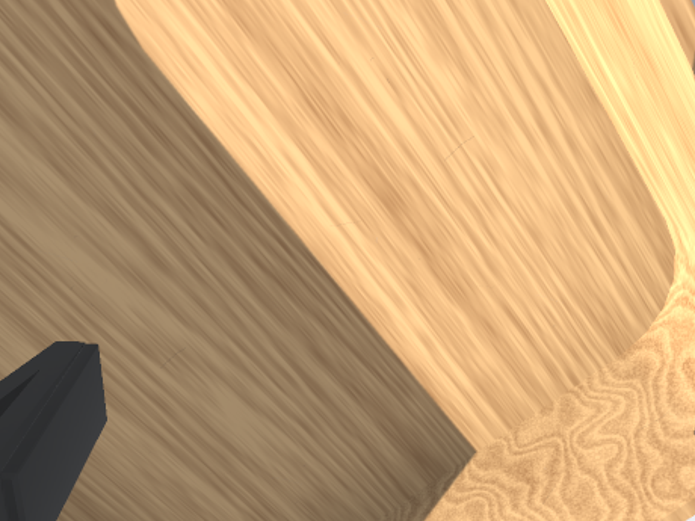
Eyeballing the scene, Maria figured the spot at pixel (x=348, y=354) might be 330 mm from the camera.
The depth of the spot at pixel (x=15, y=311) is 233 mm.
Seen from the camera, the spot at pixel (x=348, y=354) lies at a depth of 258 mm.
